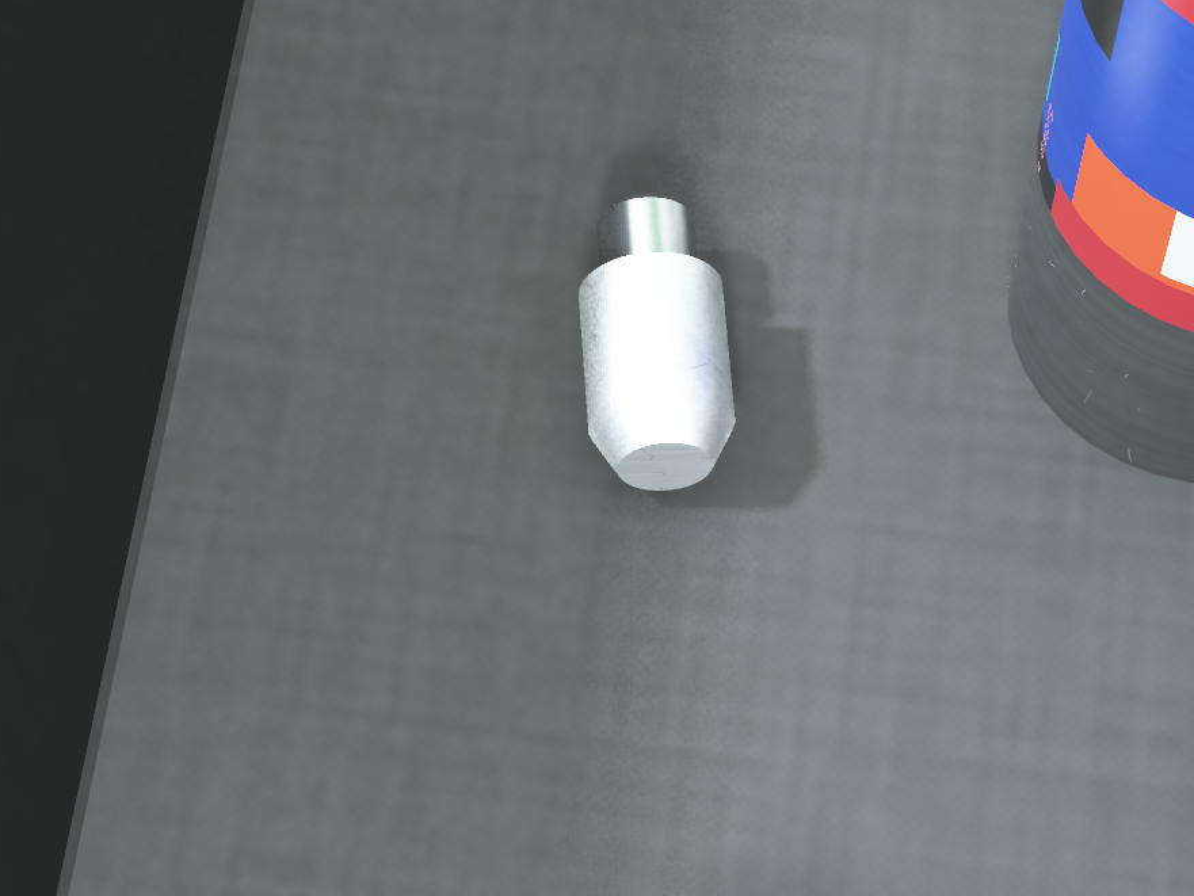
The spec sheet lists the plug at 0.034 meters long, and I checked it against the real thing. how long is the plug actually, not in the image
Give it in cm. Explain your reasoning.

Actual size = 3.4 cm (given)
Answer: 3.4 cm
